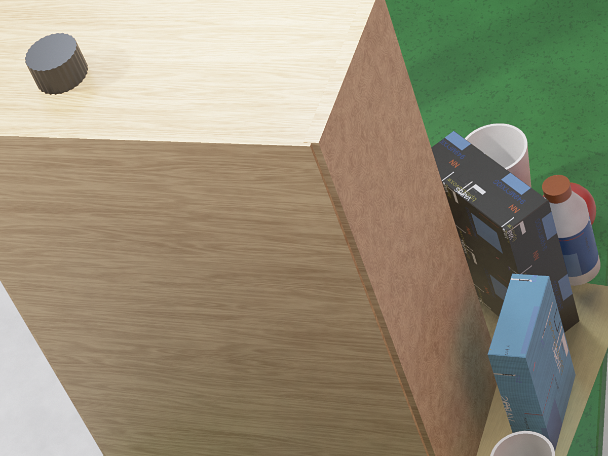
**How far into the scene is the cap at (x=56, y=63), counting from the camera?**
1.63 m

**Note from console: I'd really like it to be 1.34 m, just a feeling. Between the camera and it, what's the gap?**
1.63 m

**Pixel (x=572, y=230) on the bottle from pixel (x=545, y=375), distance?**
0.2 m

